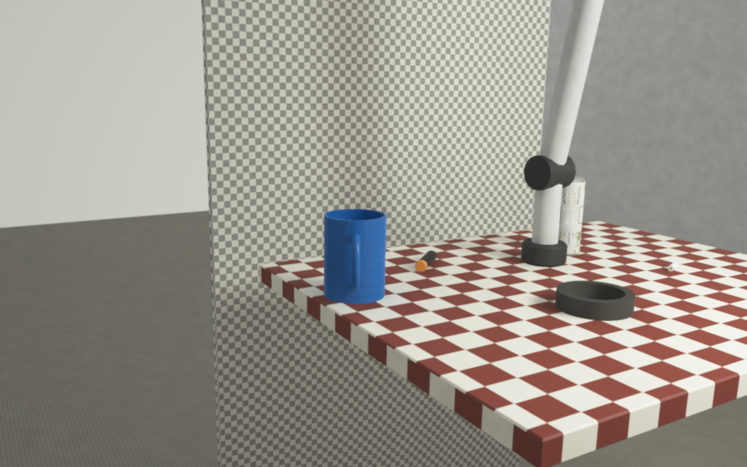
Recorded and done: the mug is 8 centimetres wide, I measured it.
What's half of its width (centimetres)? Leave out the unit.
4

